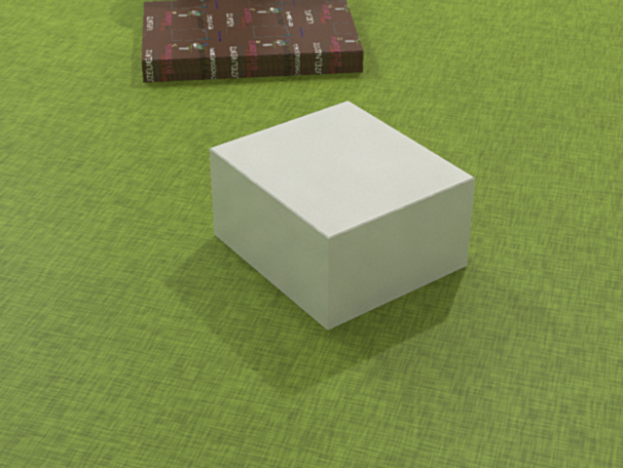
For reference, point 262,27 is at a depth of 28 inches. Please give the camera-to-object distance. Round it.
28 inches

